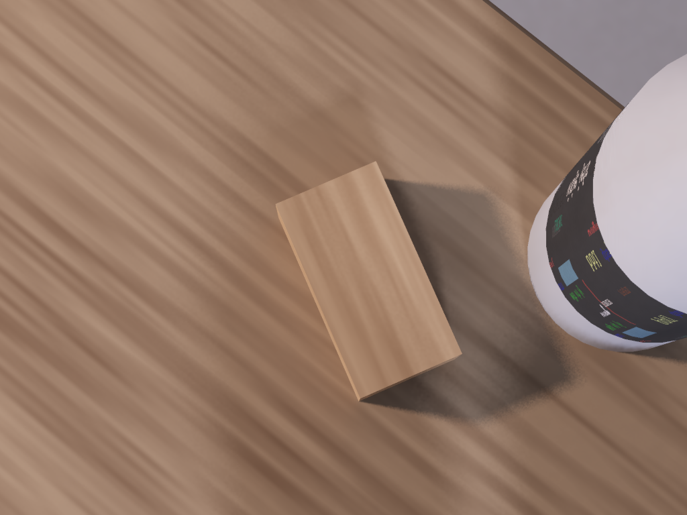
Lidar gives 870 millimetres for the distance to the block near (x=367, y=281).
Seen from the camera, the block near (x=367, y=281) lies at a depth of 870 millimetres.
